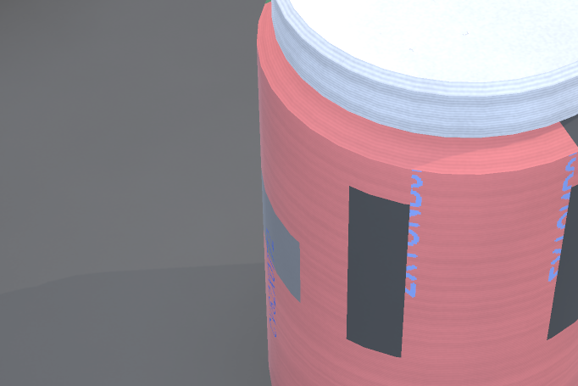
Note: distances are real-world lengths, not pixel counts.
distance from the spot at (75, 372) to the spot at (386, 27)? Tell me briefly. Looks like 16.3 centimetres.
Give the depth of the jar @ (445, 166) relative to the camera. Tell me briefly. 31.8 centimetres, roughly.
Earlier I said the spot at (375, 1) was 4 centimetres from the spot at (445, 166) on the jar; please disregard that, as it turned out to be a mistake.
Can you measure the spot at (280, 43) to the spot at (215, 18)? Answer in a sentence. The distance is about 21.1 centimetres.
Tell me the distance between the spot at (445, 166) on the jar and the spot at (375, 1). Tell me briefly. ~3.8 centimetres
